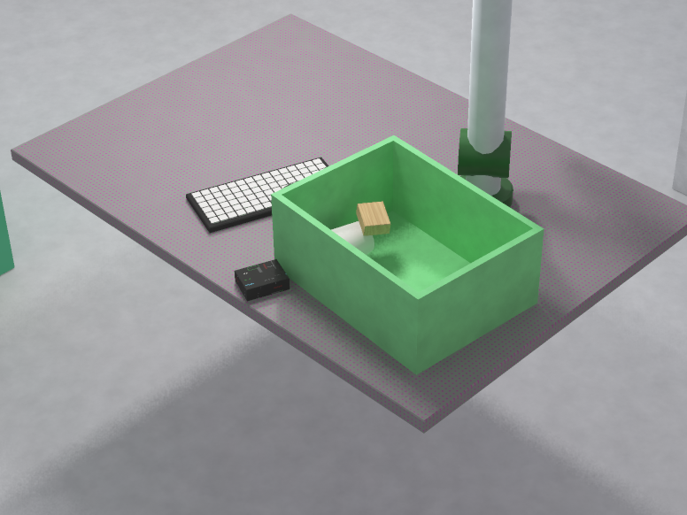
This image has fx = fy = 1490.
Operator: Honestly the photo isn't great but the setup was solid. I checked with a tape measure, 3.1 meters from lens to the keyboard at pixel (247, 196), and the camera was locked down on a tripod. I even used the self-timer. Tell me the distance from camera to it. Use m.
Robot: 3.1
